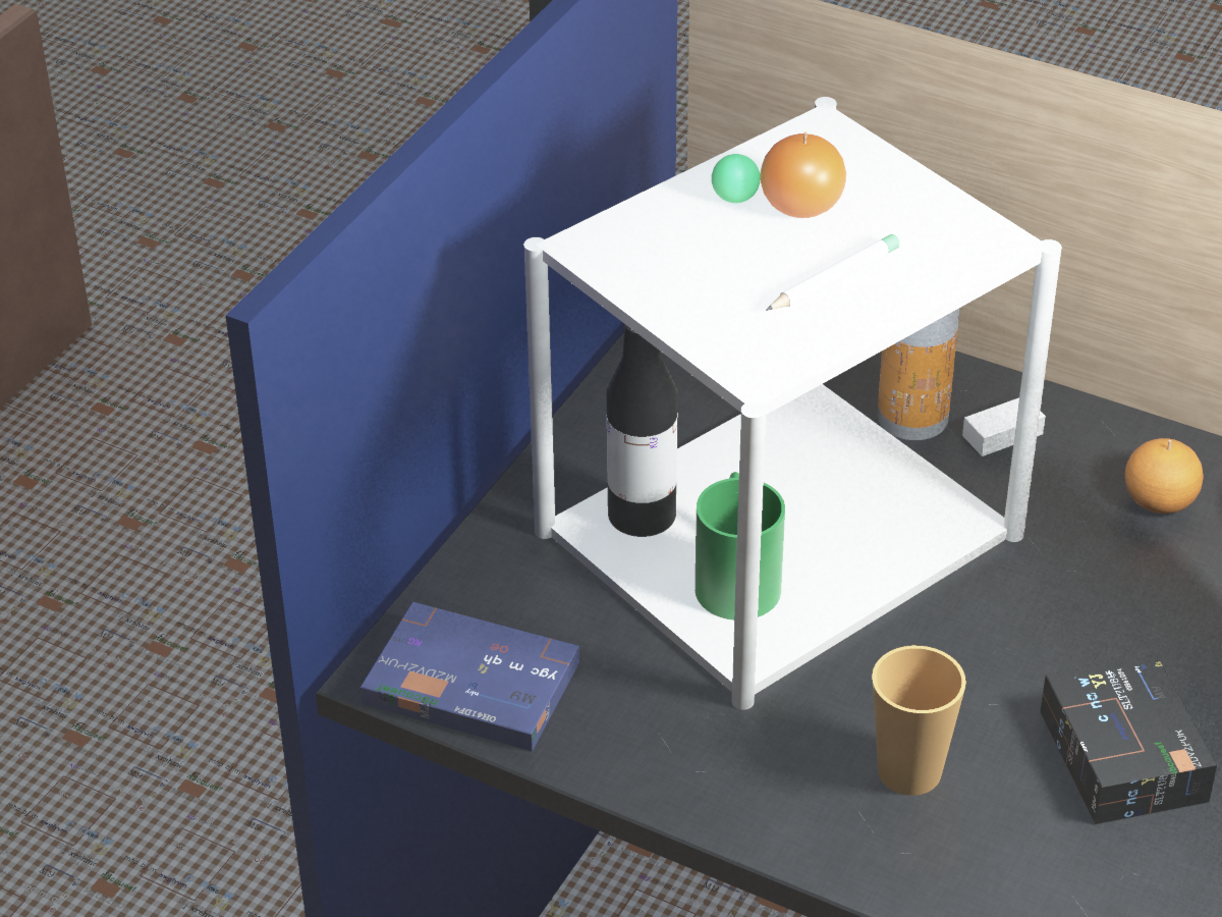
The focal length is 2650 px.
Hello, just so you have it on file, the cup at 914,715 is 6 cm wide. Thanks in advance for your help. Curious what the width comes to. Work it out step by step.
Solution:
Physical size ≈ 6.0 cm (as stated)
So the width is 6.0 cm.
